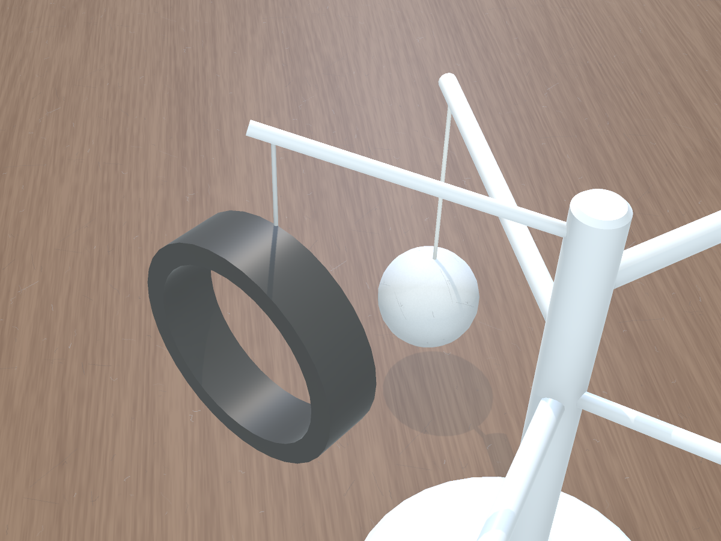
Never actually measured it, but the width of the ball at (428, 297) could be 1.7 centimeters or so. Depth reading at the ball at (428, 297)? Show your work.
Actual size ≈ 5.5 cm
Opposite edges: (378, 296), (479, 296)
Size in pixels = 479 − 378 = 101 px
Focal length ≈ 1060 px
Distance from the camera = focal length × actual size / size in pixels = 1060 × 5.5 / 101 = 57.7 cm
